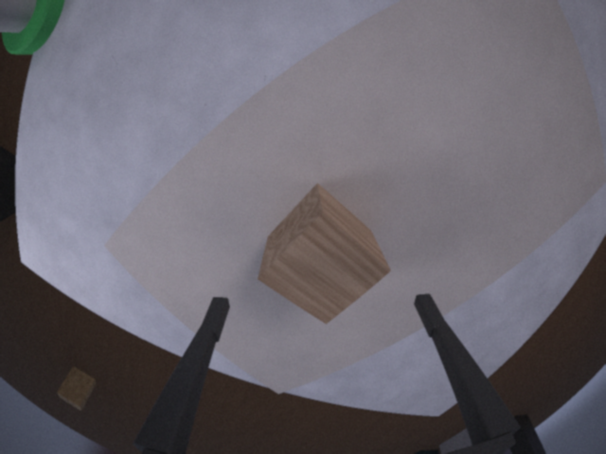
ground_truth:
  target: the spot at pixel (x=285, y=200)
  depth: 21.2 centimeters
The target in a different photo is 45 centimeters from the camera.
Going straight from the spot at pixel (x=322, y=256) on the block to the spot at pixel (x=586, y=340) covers 280.5 centimeters.
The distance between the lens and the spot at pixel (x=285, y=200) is 21.2 centimeters.
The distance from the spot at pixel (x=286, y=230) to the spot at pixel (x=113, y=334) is 146.2 centimeters.
